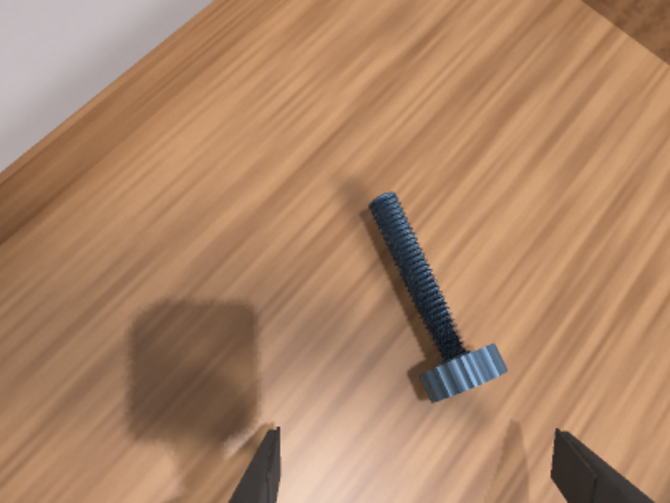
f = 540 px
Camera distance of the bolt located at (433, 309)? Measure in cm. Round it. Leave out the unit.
16

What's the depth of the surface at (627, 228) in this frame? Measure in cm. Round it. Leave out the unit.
19

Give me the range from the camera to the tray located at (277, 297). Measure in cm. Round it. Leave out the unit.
17

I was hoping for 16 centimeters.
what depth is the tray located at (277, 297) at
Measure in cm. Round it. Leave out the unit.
17

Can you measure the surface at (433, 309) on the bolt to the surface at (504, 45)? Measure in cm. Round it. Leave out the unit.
12

